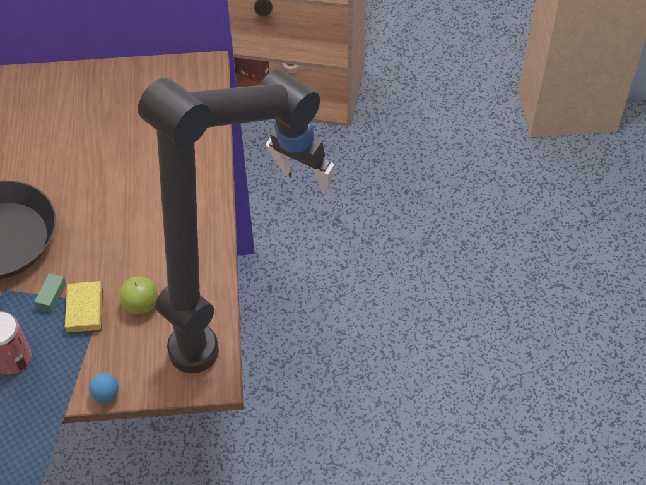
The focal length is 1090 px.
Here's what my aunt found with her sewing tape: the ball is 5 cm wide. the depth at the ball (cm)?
191 cm.

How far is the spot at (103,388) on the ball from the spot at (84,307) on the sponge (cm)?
19 cm.

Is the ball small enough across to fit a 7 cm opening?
Yes.

